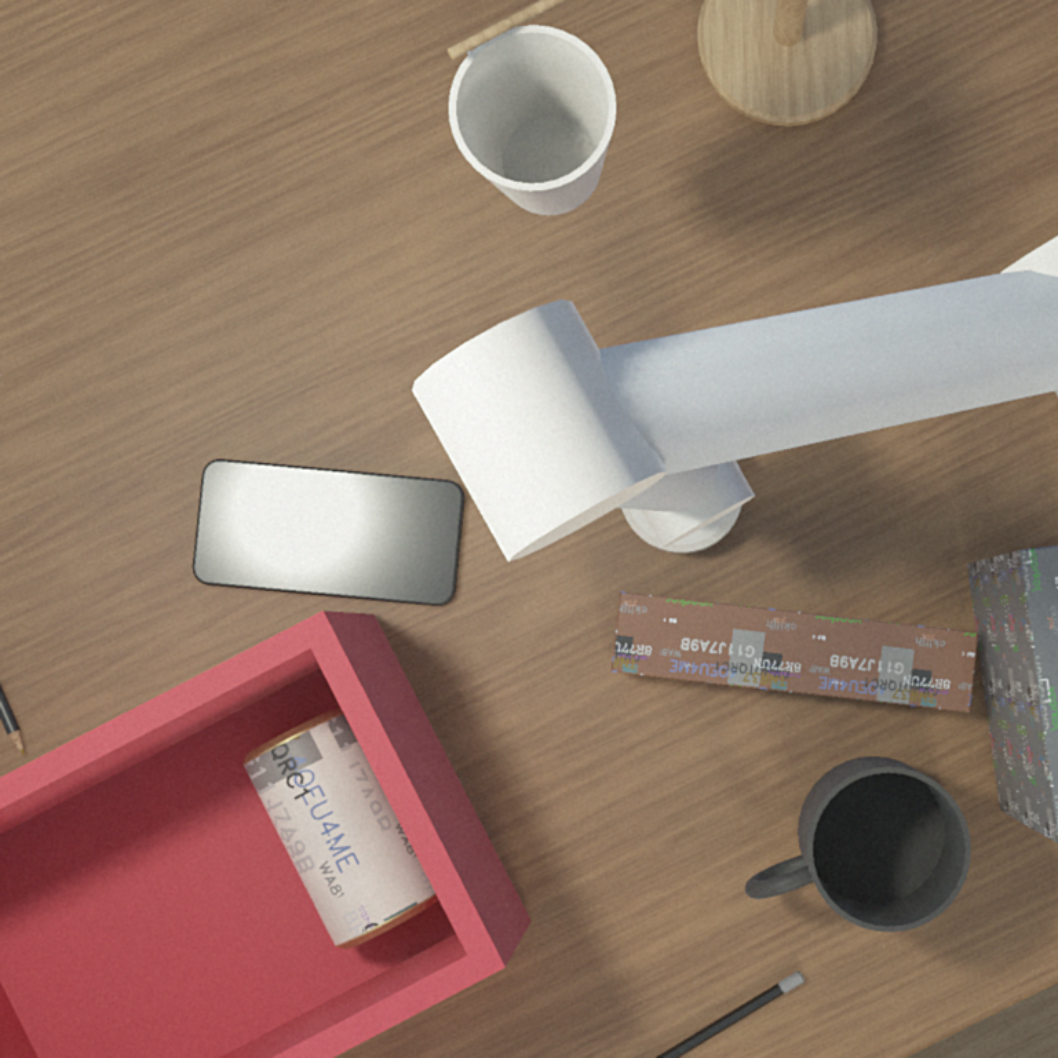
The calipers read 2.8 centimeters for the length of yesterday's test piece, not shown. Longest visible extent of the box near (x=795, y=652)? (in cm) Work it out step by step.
Distance ≈ 119.1 cm
Edges: (616, 631), (972, 672)
Span in the image = √((972 - 616)² + (672 - 631)²) = 358 px
Focal length ≈ 2120 px
Physical span = distance · span in the image / focal length = 119.1 · 358 / 2120 = 20.1 cm
